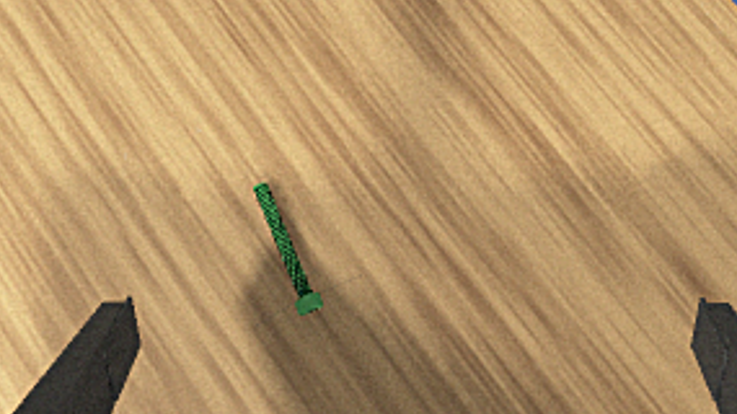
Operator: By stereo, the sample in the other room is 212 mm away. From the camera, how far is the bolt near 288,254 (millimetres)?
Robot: That's 202 mm.
